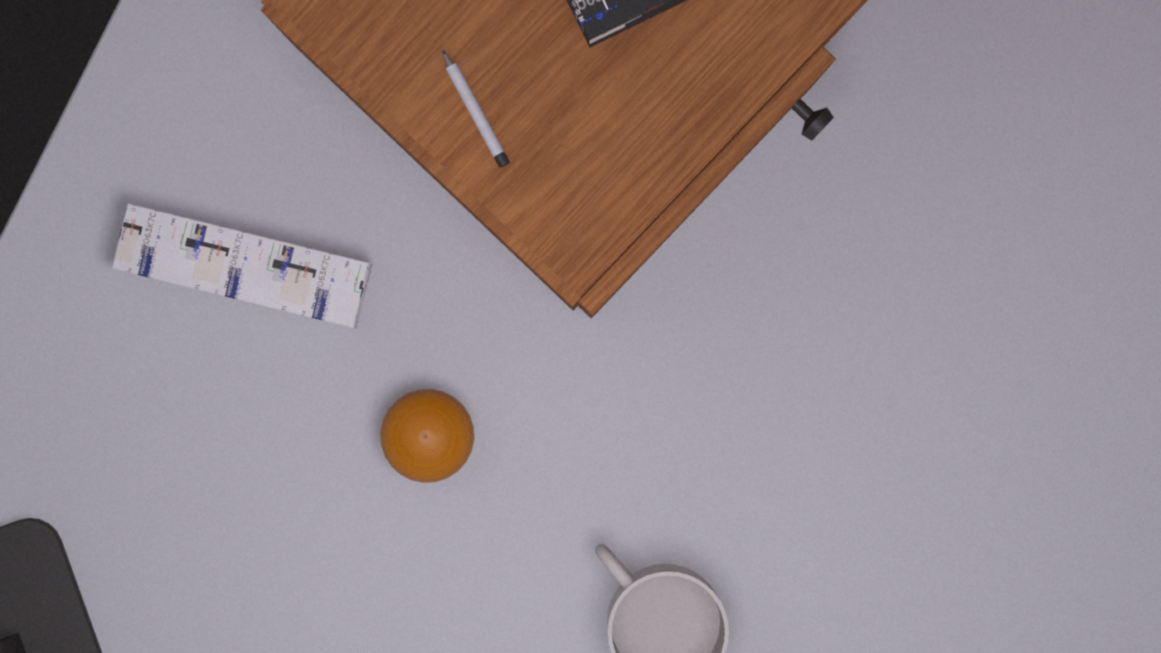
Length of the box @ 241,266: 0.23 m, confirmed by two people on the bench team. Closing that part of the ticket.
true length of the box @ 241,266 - 0.23 m
